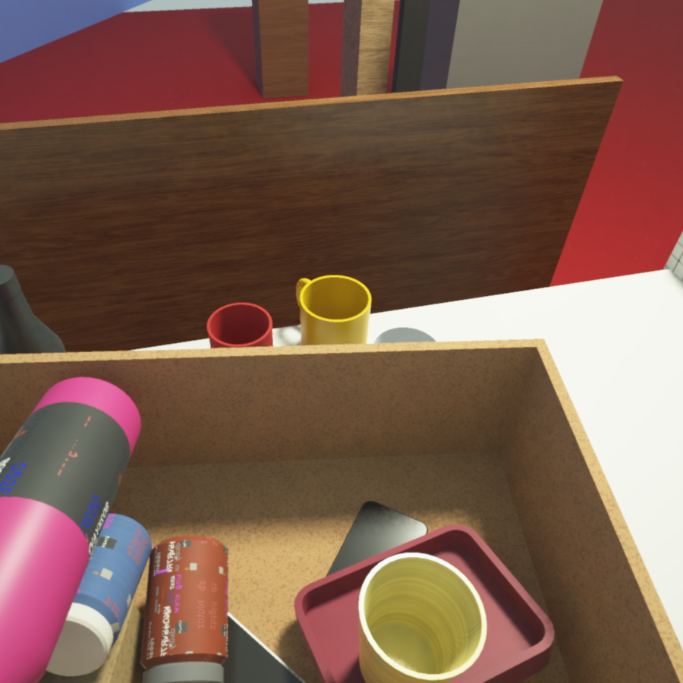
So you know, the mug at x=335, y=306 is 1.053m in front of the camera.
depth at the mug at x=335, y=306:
1.053m
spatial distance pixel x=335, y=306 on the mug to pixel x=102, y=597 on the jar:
0.61m
